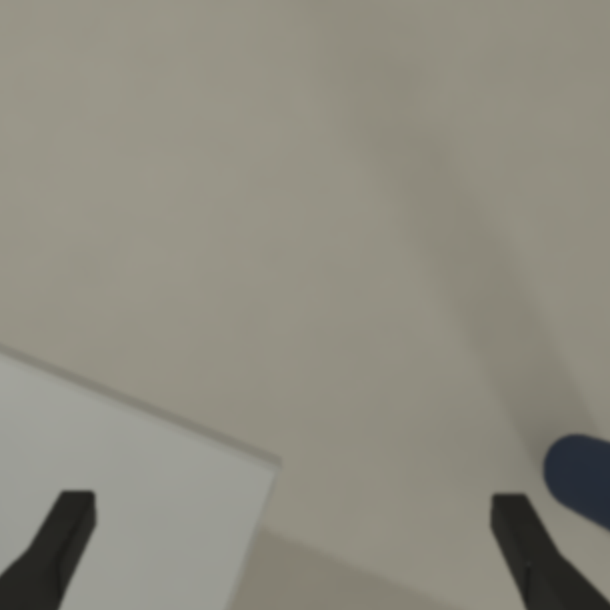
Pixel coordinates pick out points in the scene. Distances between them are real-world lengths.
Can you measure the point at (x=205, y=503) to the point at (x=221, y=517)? About 0.7 cm.
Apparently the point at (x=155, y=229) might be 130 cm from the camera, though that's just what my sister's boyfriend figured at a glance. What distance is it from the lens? About 88.4 cm.
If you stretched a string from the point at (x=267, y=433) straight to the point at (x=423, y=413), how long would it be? About 19.2 cm.
